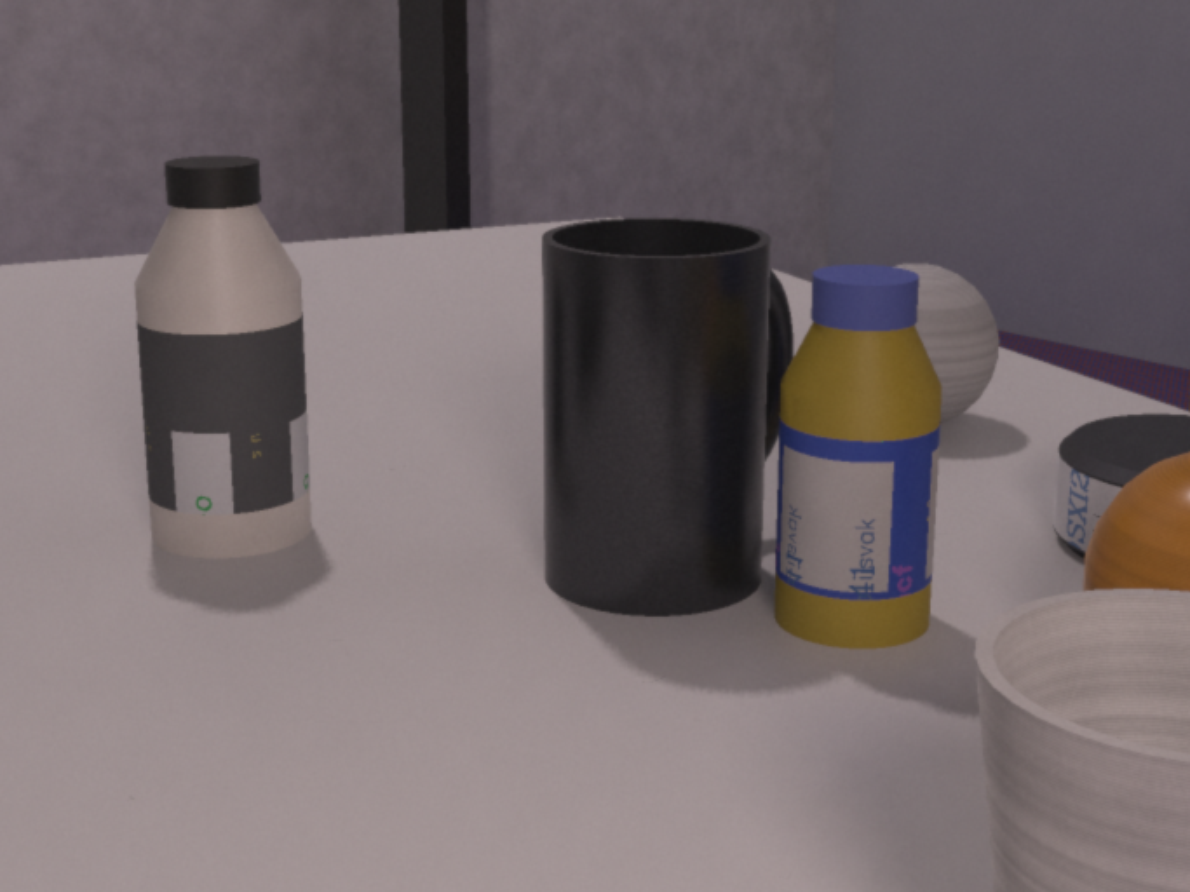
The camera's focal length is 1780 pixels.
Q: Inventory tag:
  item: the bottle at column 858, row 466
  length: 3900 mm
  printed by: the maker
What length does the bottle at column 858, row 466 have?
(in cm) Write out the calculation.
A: 3900 mm can't be right, so I'll go by the picture.
Depth ≈ 50.7 cm
Endpoints: (849, 647), (867, 265)
Span in pixels = √((867 − 849)² + (647 − 265)²) = 382 px
Actual span = depth × span in pixels ÷ focal length = 50.7 × 382 ÷ 1780 = 10.9 cm
